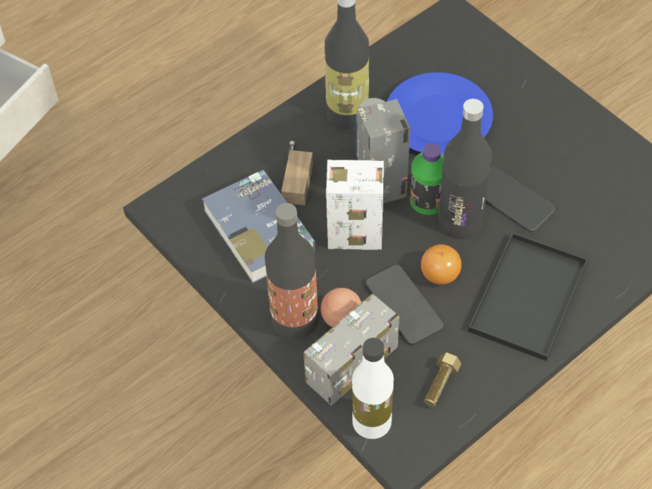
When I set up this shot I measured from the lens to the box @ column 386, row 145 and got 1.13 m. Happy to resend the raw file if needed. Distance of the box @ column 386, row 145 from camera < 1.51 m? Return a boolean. true
